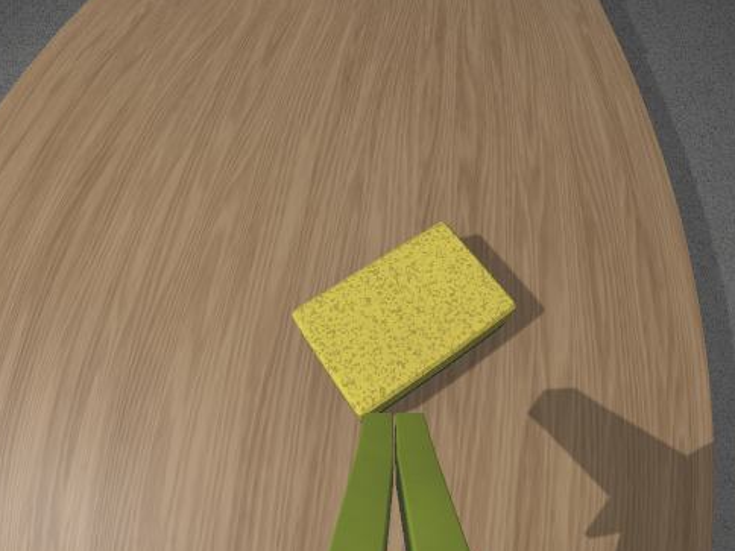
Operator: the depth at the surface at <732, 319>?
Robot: About 101 centimetres.
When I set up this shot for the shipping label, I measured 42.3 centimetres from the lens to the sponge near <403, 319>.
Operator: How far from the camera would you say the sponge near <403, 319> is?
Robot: Based on your figure, 42.3 centimetres.
